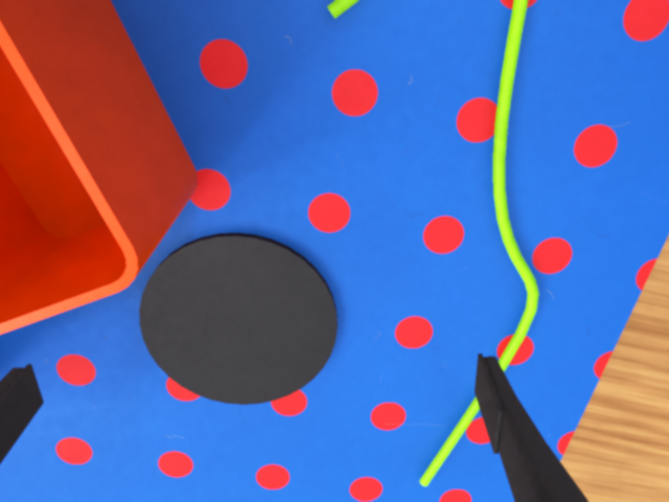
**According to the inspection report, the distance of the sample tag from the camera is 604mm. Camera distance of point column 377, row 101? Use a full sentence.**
The scene depth at point column 377, row 101 is 223mm.

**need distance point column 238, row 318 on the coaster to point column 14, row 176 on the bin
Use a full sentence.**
Between point column 238, row 318 on the coaster and point column 14, row 176 on the bin, the distance is 107mm.

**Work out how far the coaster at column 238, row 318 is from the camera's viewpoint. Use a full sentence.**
Measured from the camera, the coaster at column 238, row 318 is 259mm away.

